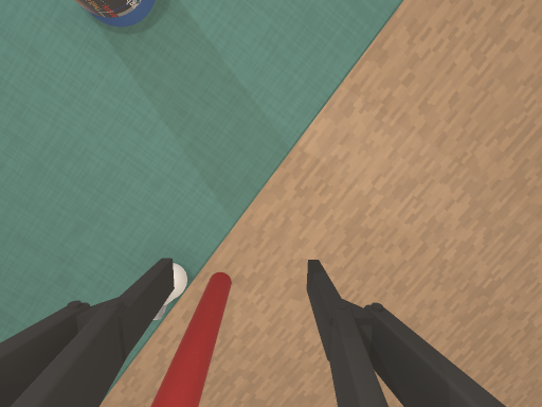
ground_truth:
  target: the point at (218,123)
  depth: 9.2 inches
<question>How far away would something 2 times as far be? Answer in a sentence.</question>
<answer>Going by the figure you gave, it's 18.4 inches.</answer>
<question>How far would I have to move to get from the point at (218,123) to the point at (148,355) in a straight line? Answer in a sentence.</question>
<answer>In the real scene, the point at (218,123) and the point at (148,355) are separated by 47.3 inches, point to point.</answer>
